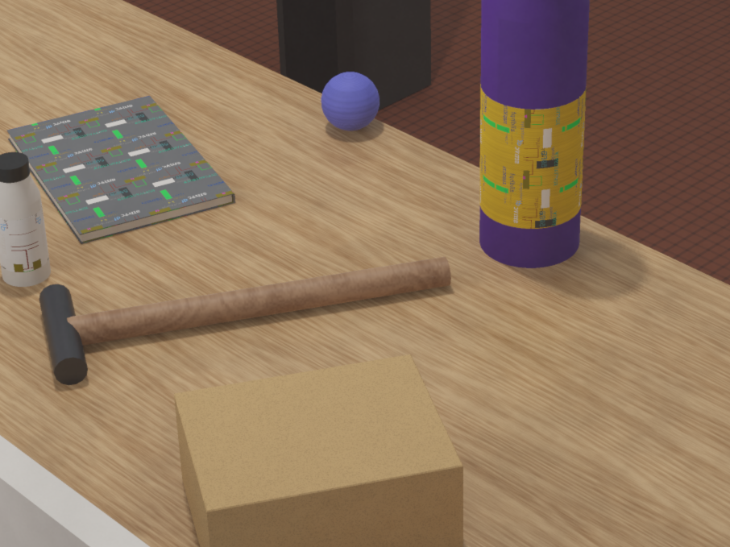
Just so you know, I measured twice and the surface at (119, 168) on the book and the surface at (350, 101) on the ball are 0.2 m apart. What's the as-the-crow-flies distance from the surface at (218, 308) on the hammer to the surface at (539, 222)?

0.25 m.

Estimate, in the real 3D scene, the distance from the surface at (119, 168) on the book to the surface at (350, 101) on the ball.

0.2 m.

